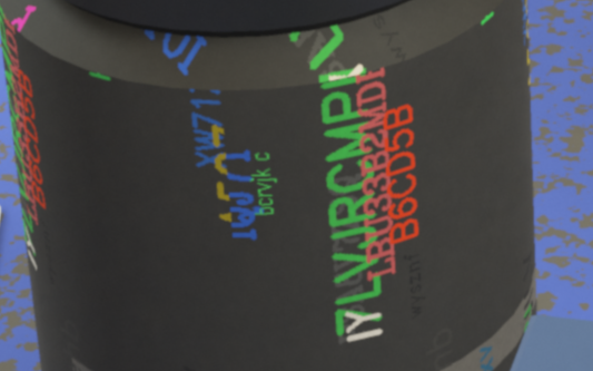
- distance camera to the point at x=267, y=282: 44 cm
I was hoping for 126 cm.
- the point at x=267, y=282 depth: 44 cm
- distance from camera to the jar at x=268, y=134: 43 cm
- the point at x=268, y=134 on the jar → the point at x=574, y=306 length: 13 cm
